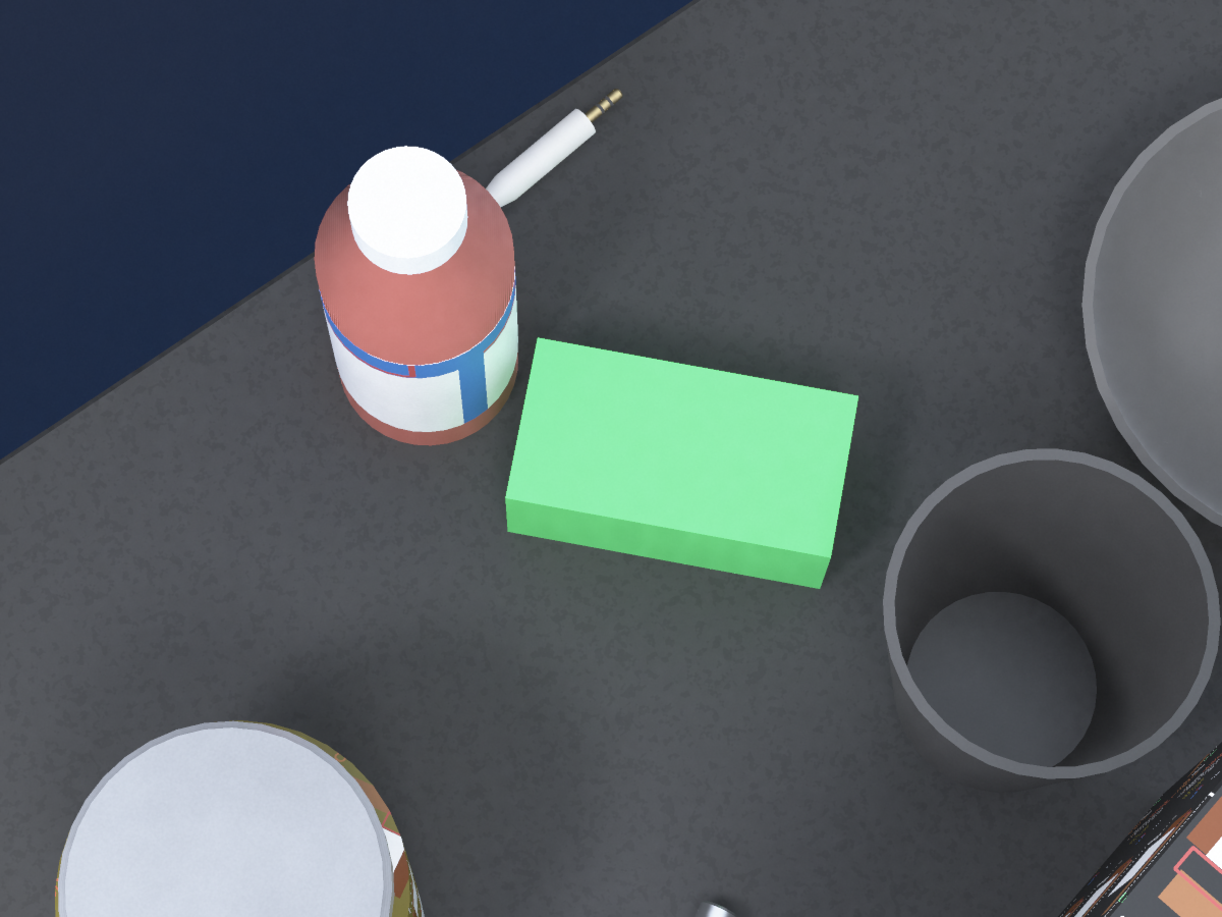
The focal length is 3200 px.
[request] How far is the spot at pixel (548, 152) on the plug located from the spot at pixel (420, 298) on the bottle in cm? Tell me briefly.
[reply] Looks like 13.3 centimetres.
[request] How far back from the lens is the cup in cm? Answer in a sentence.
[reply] The depth is 92 centimetres.
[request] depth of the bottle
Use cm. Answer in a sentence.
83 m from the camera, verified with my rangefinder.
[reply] I think there's been a mix-up: it looks like 83 centimetres, not 83 m.
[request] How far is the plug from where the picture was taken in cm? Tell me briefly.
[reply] Maybe 95 centimetres.
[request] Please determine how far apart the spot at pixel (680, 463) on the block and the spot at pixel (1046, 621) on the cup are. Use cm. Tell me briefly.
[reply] 11.8 centimetres or so.
